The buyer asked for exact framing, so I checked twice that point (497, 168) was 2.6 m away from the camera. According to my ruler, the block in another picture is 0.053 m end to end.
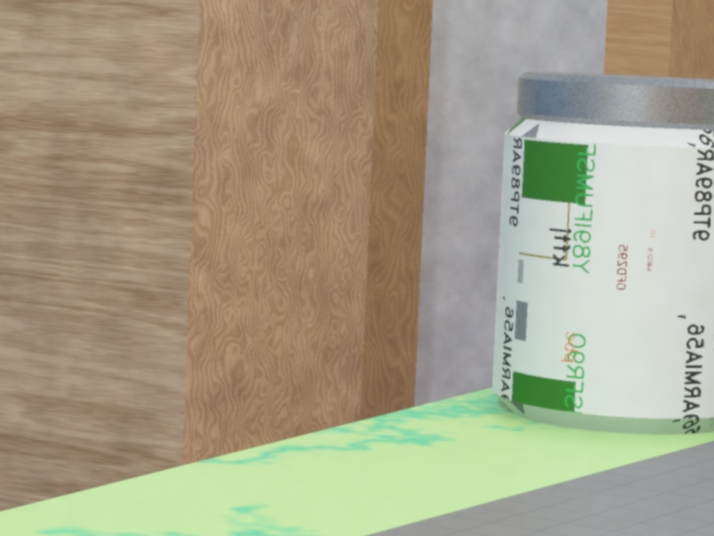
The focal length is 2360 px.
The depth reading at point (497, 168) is 2.6 m.
